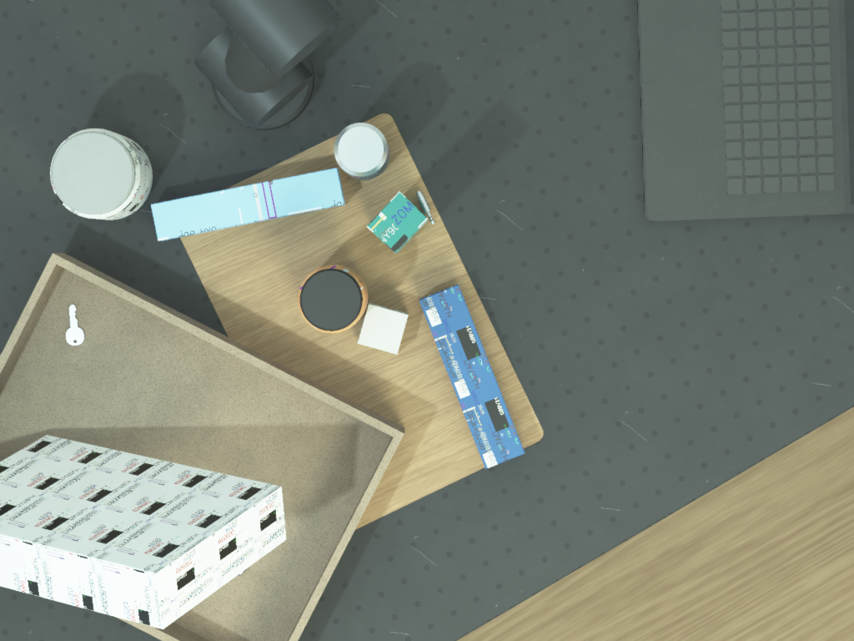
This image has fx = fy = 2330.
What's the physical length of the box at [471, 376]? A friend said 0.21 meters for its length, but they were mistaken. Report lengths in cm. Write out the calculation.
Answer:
Distance ≈ 239.9 cm
Opposite edges: (438, 292), (505, 460)
Size in the image = √((505 - 438)² + (460 - 292)²) = 181 px
Physical size = distance · size in the image / focal length = 239.9 · 181 / 2330 = 18.6 cm
